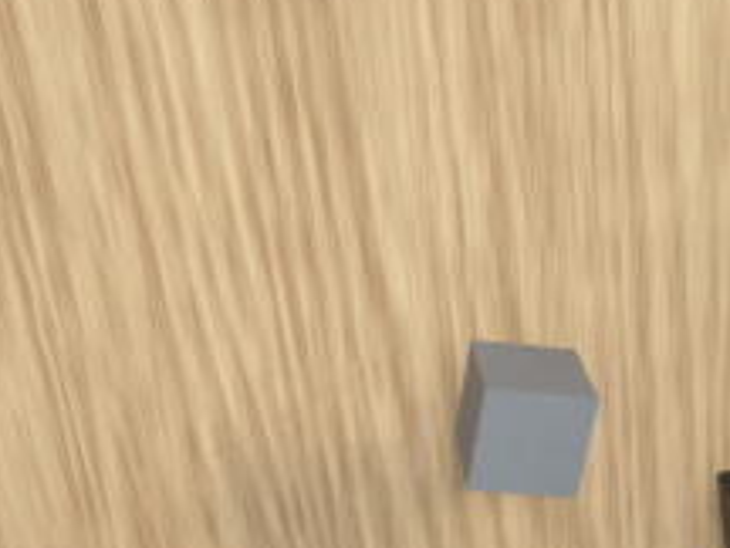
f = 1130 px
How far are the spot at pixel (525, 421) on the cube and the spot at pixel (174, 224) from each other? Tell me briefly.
About 4.4in.
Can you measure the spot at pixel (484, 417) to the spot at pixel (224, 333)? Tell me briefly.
About 3.1in apart.
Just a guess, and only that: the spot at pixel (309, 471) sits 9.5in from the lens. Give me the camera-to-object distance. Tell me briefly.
13.6in, roughly.
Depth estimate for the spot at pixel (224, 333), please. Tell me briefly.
Somewhere near 12.9in.
